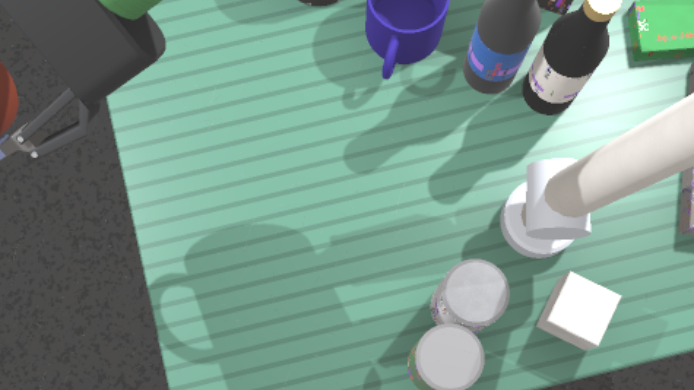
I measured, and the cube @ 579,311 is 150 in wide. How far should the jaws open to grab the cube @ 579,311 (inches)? It looks closer to 2.6 in, so I'd double-check that 150 in.
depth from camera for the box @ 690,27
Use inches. Looks like 40.7 in.
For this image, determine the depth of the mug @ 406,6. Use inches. The depth is 41.9 in.
